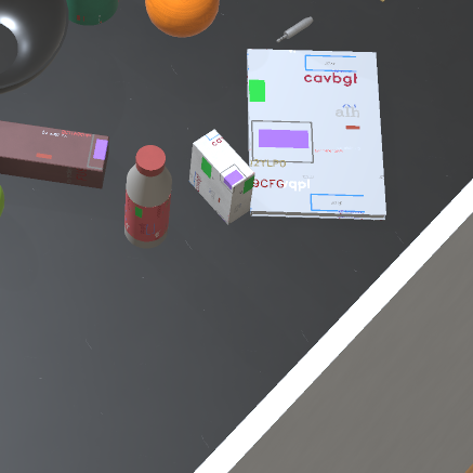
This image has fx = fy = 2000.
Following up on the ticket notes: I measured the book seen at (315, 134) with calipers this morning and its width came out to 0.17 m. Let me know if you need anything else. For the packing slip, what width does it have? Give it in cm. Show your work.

Actual size ≈ 17.0 cm (as stated)
No estimate is needed, so the answer is 17.0 cm.
